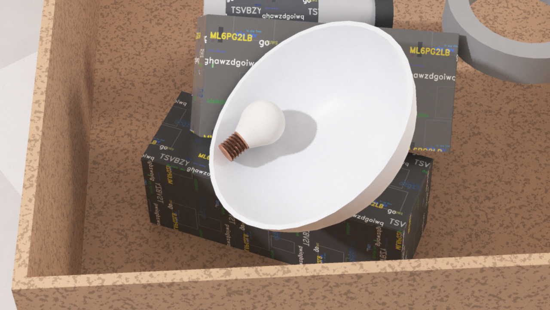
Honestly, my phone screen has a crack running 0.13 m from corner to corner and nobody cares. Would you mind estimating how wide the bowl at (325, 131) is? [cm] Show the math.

Distance from the camera ≈ 77.8 cm
Edges: (232, 214), (400, 46)
Size in the image = √((400 − 232)² + (214 − 46)²) = 238 px
Focal length ≈ 1310 px
Real size = distance from the camera × size in the image ÷ focal length = 77.8 × 238 ÷ 1310 = 14.1 cm
